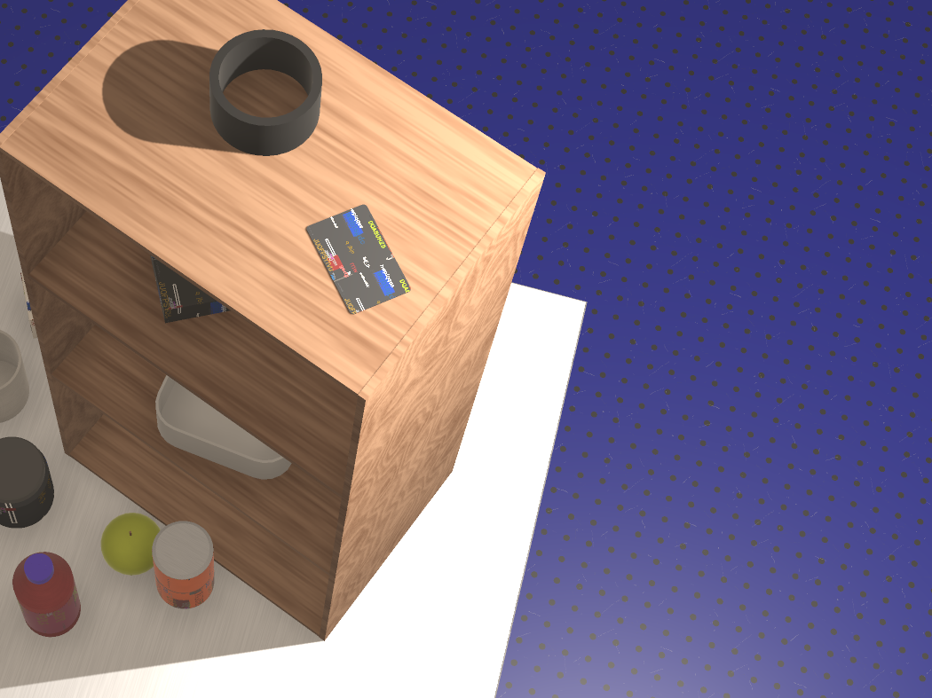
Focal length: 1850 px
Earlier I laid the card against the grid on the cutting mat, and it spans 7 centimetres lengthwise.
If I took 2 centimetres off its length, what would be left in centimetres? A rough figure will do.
5 centimetres
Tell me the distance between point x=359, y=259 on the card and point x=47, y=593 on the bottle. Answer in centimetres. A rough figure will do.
55 centimetres
